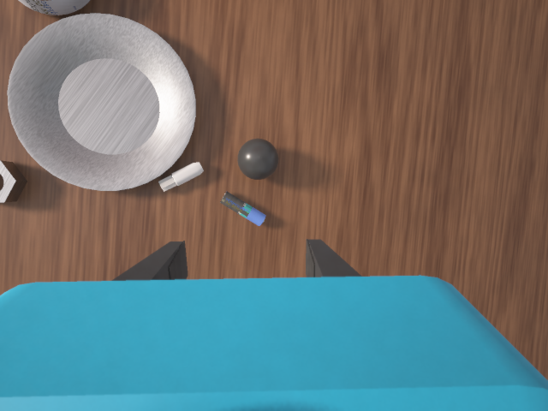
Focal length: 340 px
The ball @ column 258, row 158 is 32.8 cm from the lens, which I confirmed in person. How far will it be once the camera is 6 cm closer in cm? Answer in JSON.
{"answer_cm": 26.8}
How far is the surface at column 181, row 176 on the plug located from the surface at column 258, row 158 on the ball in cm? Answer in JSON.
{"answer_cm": 8.2}
